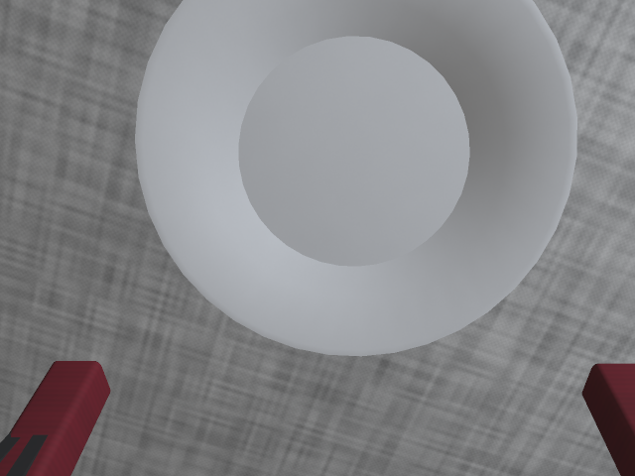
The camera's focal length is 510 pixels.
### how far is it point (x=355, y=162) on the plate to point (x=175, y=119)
about 7.1 centimeters

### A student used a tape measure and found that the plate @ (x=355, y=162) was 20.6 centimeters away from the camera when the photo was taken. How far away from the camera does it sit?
20.6 centimeters

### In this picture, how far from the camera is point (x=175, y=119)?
about 19.5 centimeters

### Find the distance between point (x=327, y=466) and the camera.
about 26.4 centimeters

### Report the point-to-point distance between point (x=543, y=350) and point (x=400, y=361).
about 6.6 centimeters

